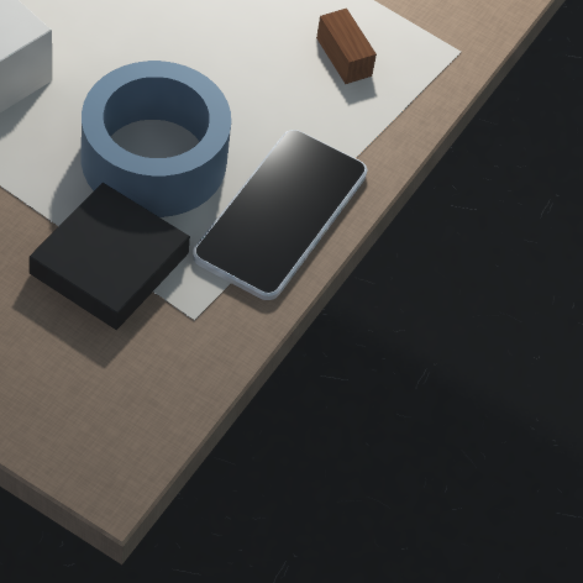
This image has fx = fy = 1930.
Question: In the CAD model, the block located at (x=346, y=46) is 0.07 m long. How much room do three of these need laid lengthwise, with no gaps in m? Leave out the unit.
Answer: 0.21

